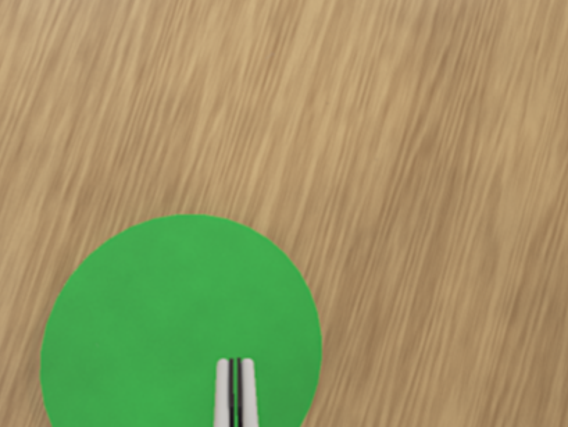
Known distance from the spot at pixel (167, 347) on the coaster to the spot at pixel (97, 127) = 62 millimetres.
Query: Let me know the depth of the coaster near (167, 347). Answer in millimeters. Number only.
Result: 159
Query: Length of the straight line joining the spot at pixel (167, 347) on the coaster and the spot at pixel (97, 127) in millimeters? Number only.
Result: 62
